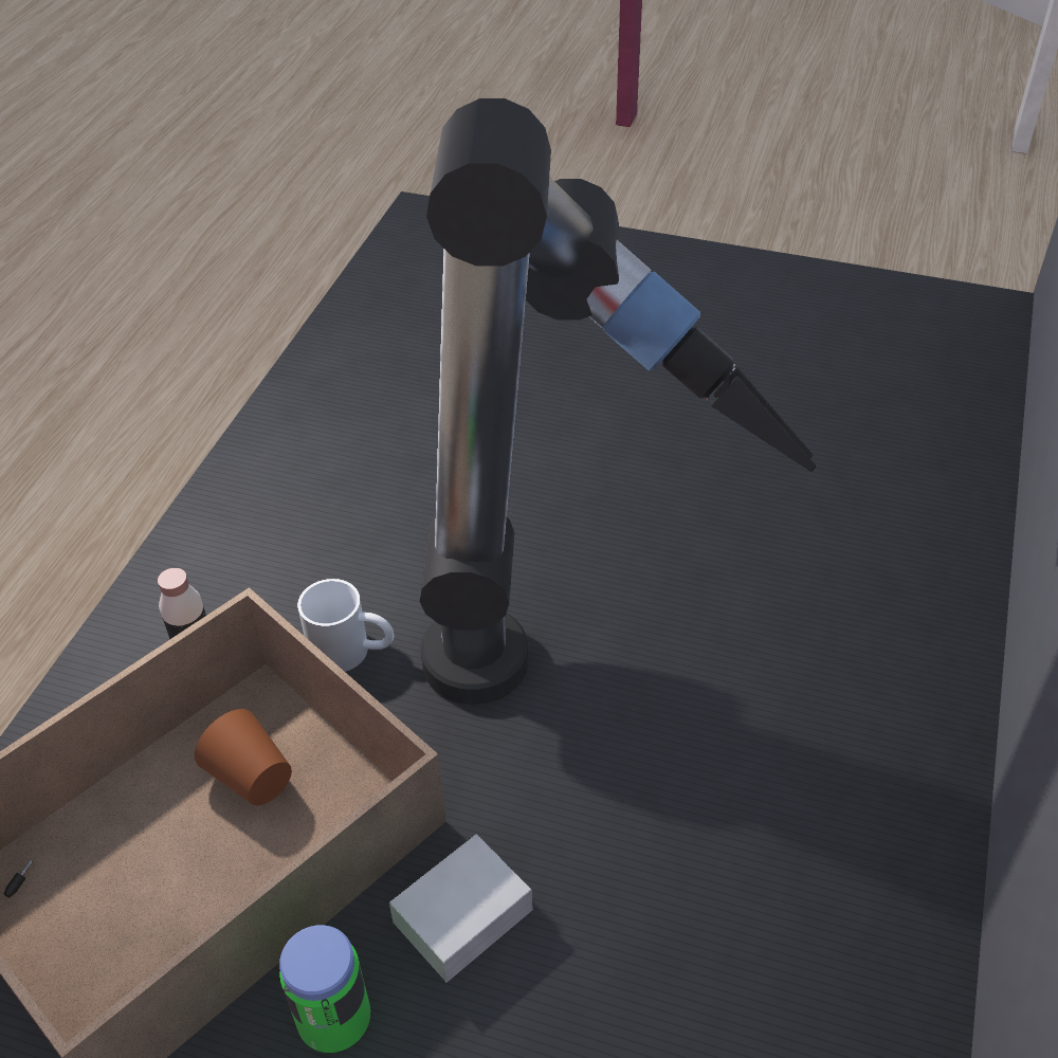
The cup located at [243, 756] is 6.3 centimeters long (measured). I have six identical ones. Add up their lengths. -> 37.8 centimeters
